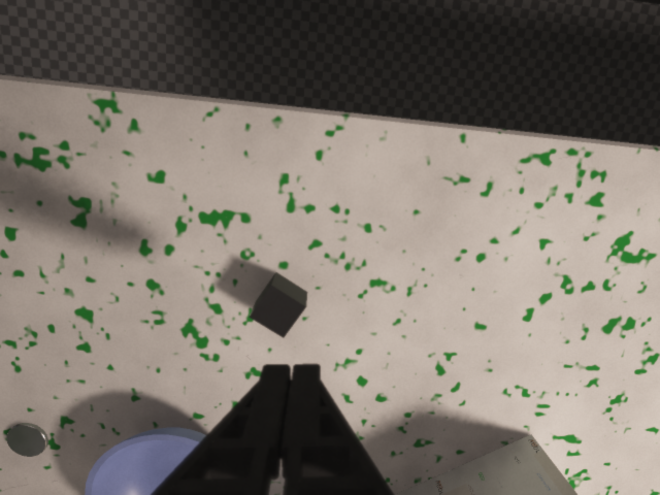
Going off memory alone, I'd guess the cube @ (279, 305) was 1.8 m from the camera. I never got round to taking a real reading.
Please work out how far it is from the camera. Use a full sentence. The depth of the cube @ (279, 305) is 0.157 m.
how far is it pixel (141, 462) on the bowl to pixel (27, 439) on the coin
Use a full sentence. The vector from pixel (141, 462) on the bowl to pixel (27, 439) on the coin has a length of 0.06 m.
